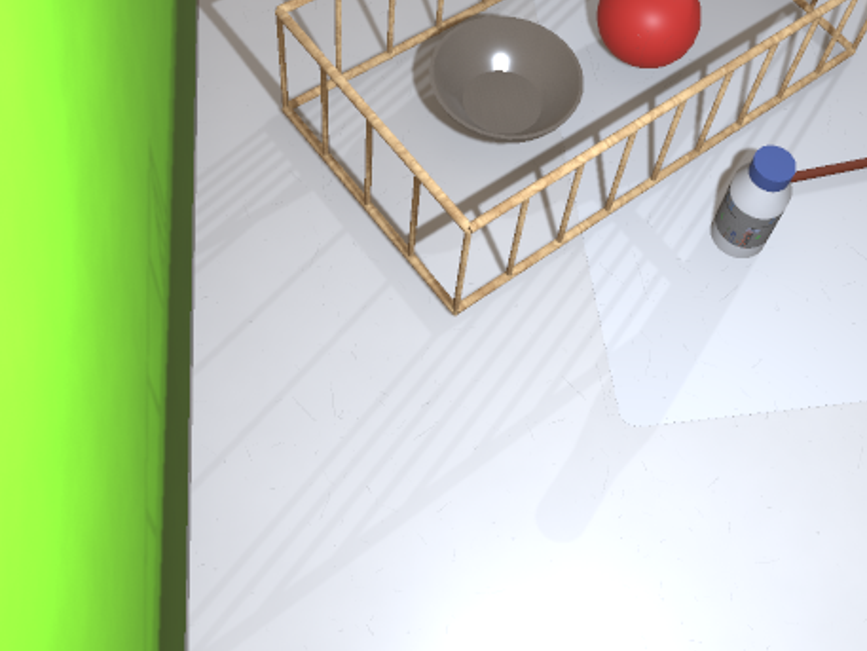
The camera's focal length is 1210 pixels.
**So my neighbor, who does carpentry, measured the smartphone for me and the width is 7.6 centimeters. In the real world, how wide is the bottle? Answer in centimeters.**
4 centimeters.

